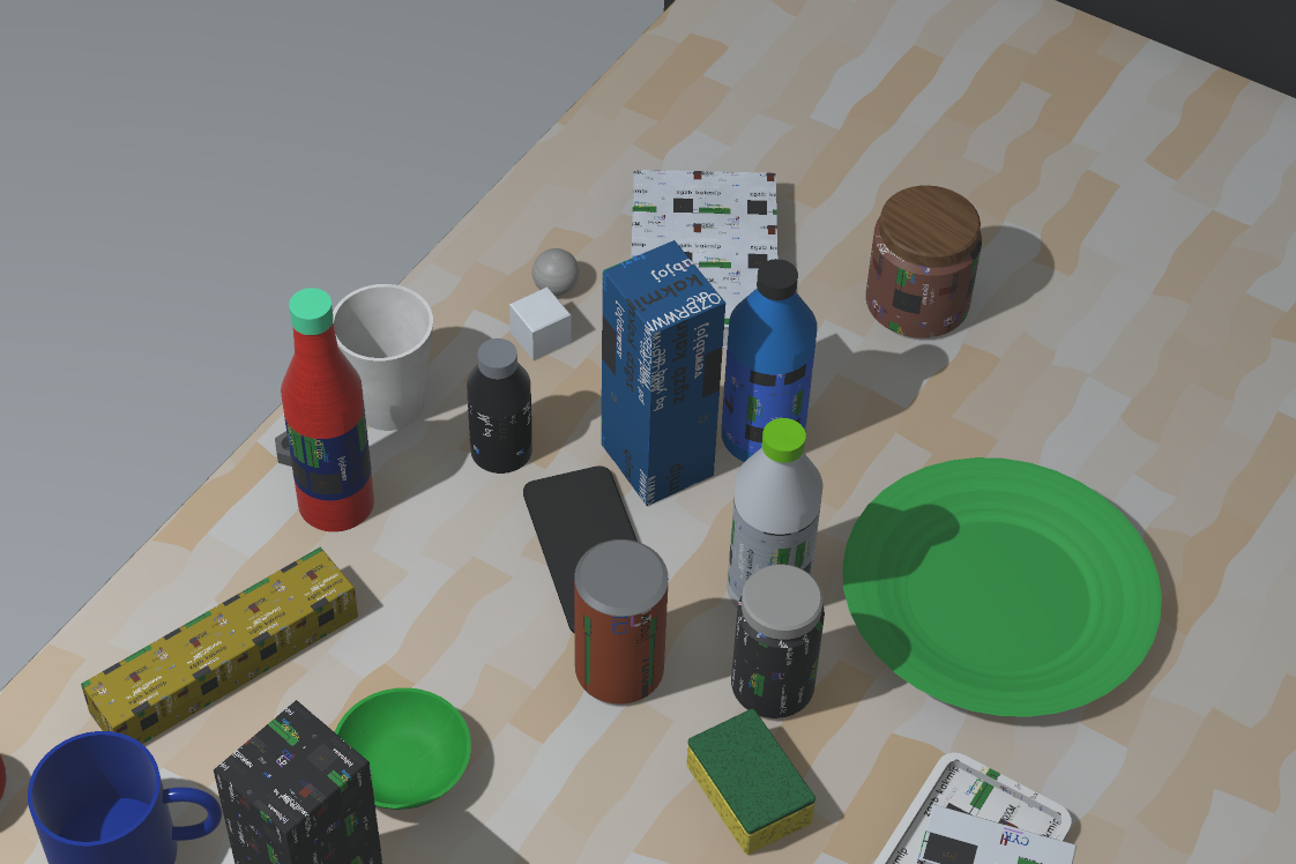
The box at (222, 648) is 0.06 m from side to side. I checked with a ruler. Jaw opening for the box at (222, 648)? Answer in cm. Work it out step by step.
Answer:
Real size = 6.0 cm (given)
Answer: 6.0 cm
